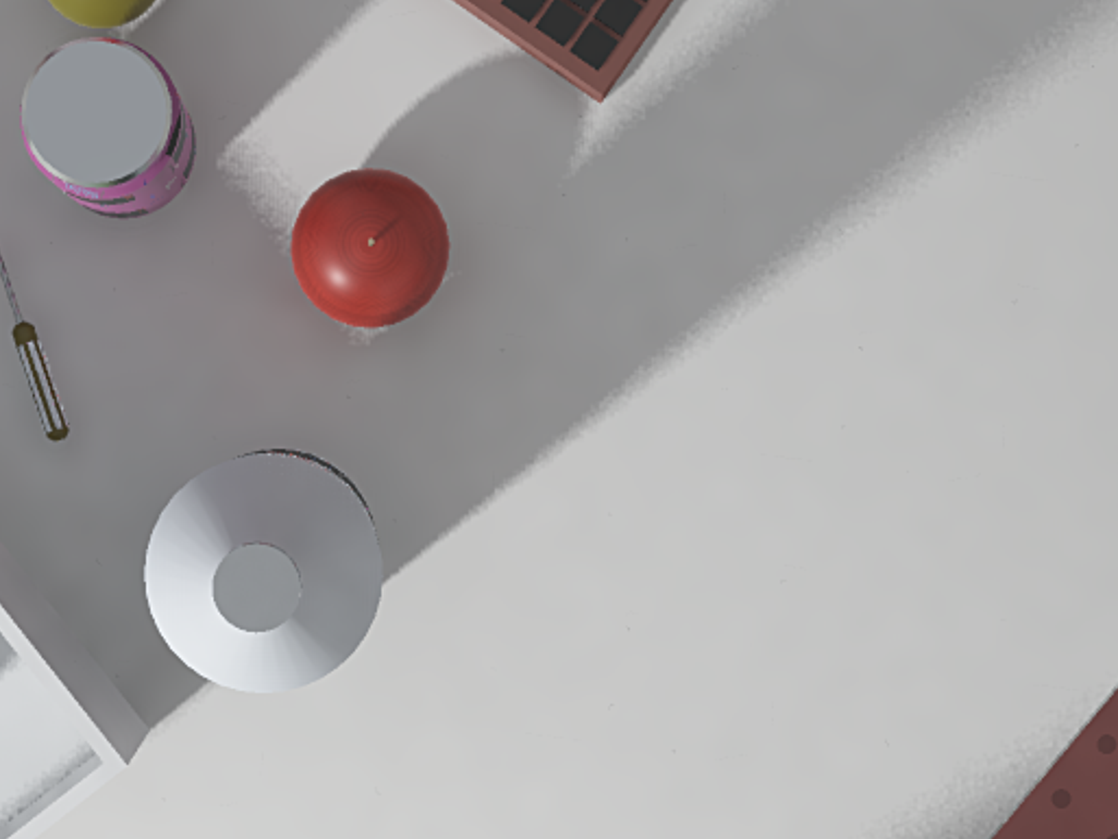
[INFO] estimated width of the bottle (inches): 3.4
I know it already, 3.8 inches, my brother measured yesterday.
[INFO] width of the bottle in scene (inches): 3.8
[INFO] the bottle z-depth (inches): 37.5
